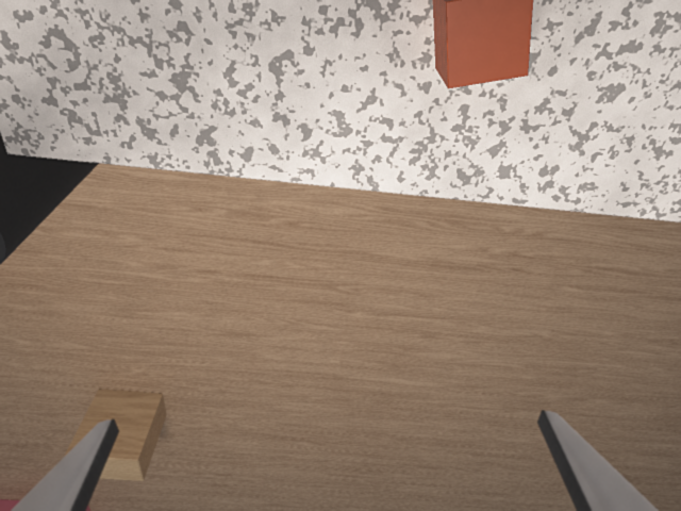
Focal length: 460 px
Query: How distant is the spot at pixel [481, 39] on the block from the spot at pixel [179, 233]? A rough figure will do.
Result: roughly 140 cm
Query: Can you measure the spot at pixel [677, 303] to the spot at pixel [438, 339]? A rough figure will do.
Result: I get 88 cm.
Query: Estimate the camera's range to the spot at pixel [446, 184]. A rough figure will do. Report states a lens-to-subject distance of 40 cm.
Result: Using the given value, 40 cm.
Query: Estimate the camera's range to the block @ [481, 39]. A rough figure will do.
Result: The camera is 28 cm from the block @ [481, 39].
